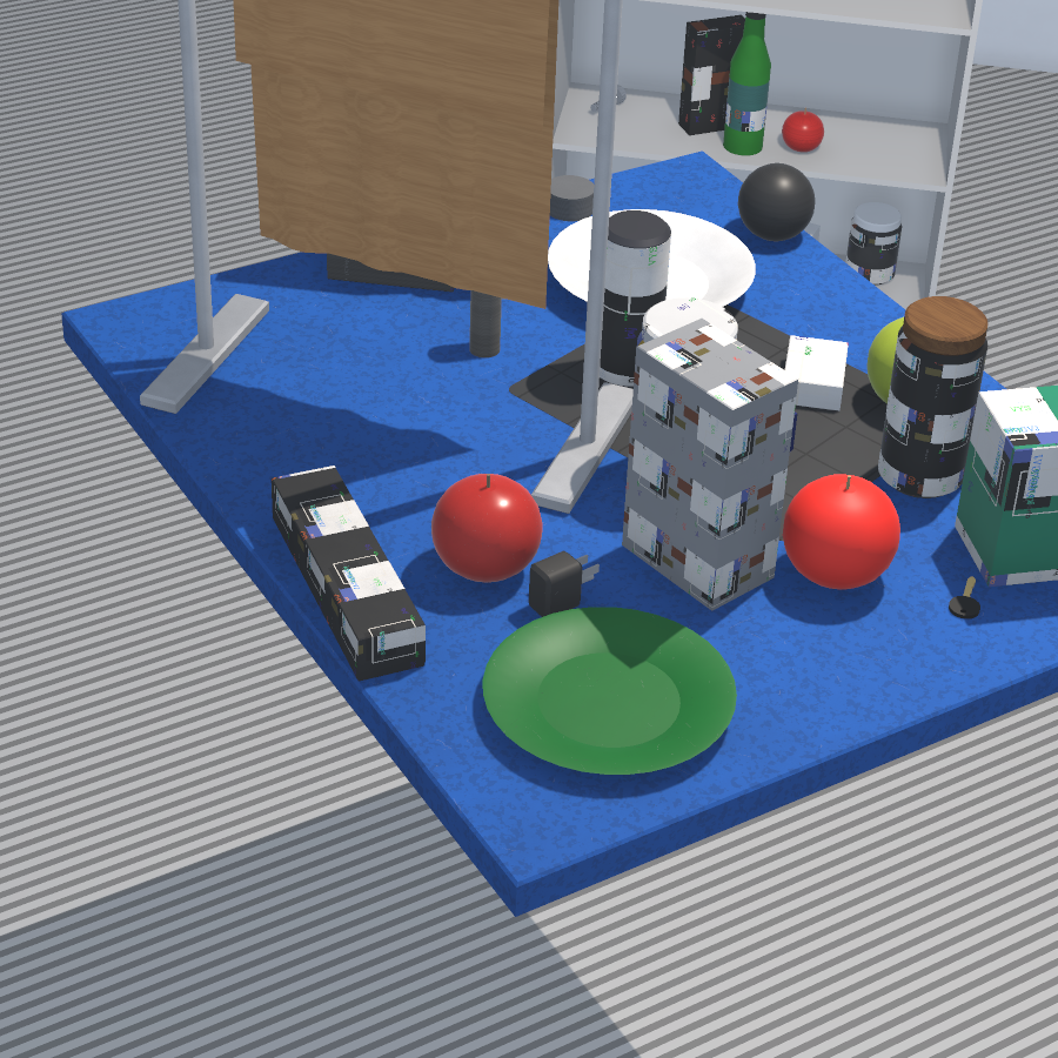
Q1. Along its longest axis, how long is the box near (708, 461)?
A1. 0.19 m

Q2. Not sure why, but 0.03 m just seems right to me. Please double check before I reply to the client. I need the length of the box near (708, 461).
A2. 0.19 m

